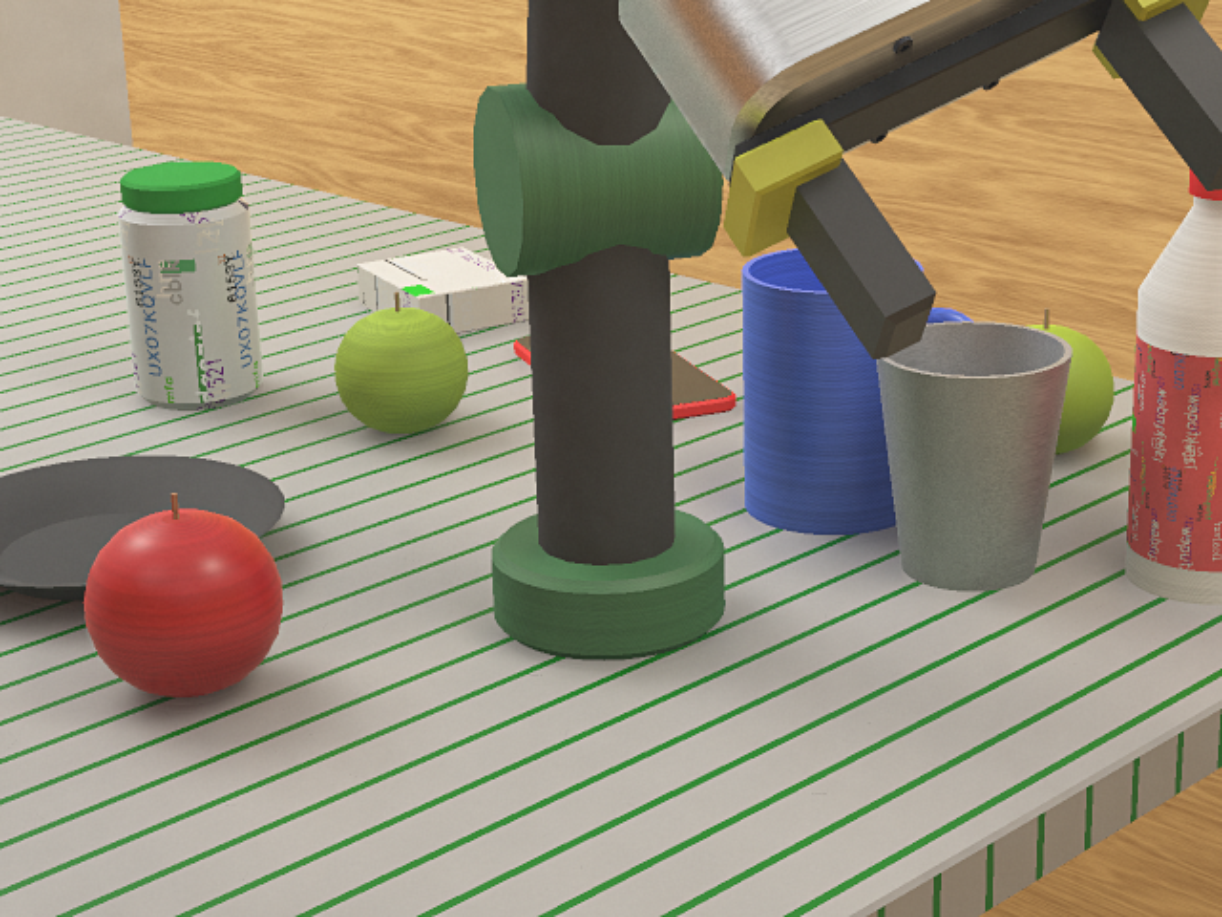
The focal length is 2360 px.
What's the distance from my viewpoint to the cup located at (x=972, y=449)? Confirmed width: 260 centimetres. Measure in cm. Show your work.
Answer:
260 centimetres can't be right, so I'll go by the picture.
Actual span ≈ 7.0 cm
Edge pixels: (887, 441), (1050, 468)
Apparent span = √((1050 - 887)² + (468 - 441)²) = 165 px
Distance from the camera = focal length · actual span / apparent span = 2360 · 7.0 / 165 = 100.1 cm
